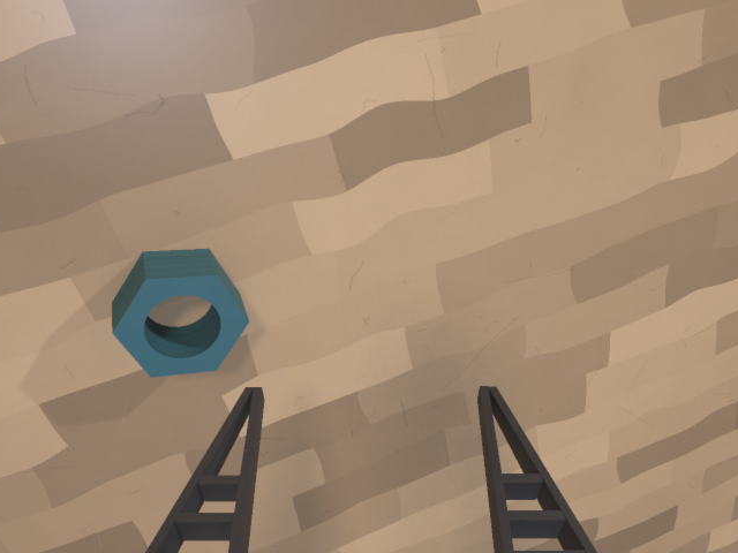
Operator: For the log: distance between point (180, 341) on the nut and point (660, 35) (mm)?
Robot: Around 142 mm.
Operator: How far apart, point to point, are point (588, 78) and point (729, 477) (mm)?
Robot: Around 202 mm.
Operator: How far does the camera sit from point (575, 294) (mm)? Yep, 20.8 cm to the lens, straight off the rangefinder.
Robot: 208 mm.
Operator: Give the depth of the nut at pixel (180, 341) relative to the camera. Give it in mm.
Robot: Around 164 mm.
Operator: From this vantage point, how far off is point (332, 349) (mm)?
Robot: Around 188 mm.
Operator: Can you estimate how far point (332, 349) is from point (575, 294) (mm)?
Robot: Around 77 mm.
